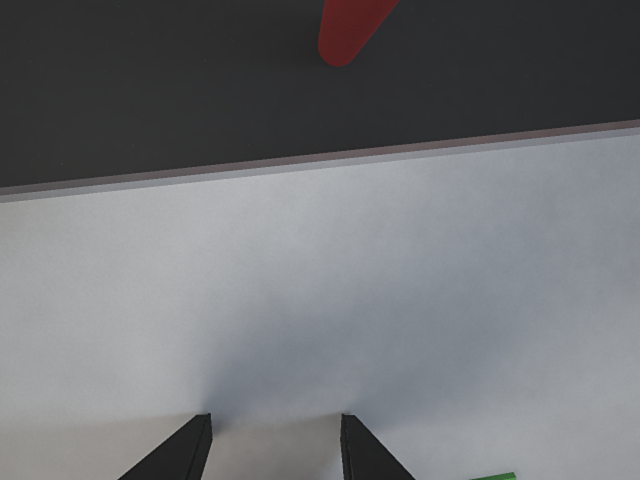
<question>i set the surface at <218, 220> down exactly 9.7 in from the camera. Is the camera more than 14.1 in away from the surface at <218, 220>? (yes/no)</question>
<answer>No.</answer>
